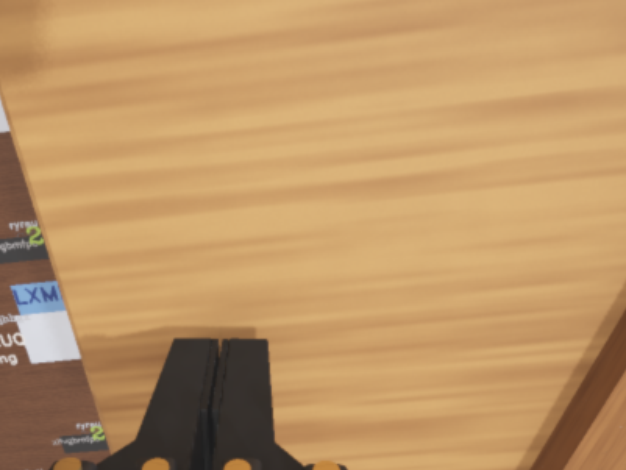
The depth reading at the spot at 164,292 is 0.15 meters.
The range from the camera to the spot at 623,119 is 0.137 meters.
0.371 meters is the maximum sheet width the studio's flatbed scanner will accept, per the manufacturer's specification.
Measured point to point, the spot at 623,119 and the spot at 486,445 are 0.091 meters apart.
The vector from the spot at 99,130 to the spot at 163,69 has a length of 0.019 meters.
